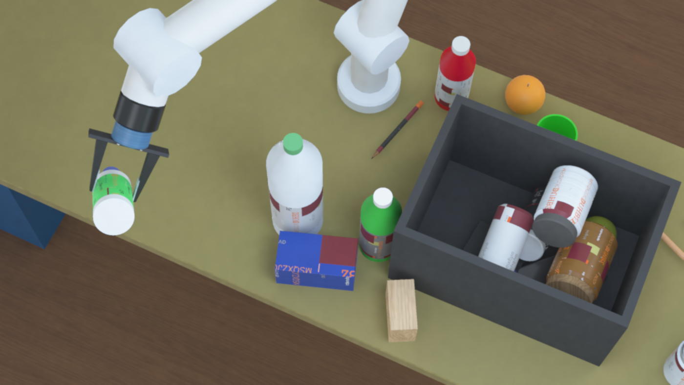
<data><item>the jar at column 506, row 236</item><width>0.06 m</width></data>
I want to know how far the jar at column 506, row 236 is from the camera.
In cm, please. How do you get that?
True size = 6.0 cm (given)
Edges: (489, 228), (525, 243)
Size in the image = sqrt((525 - 489)^2 + (243 - 228)^2) = 39 px
Focal length ≈ 1270 px
Depth = focal length * true size / size in the image = 1270 * 6.0 / 39 = 195.4 cm
